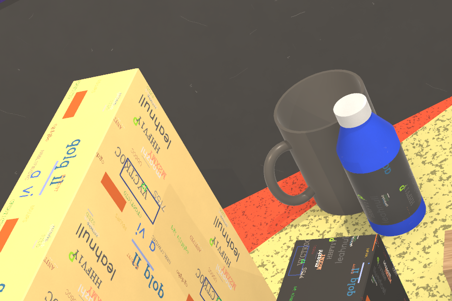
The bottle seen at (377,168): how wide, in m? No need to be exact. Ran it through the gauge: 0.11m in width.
0.11m
